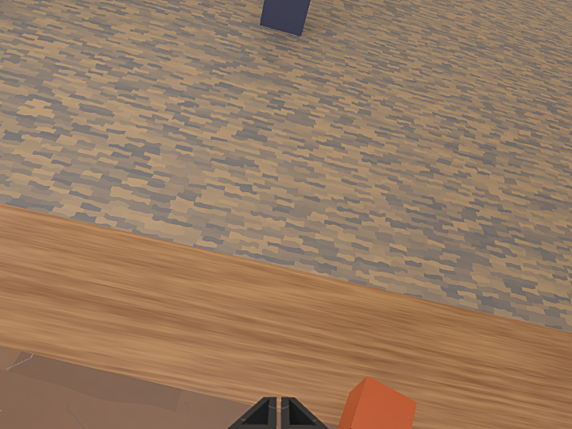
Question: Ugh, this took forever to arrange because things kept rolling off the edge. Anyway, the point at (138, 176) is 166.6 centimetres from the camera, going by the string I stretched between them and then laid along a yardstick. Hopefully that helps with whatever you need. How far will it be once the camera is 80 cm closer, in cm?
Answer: 86.6

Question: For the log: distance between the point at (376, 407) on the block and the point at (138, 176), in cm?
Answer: 152.2

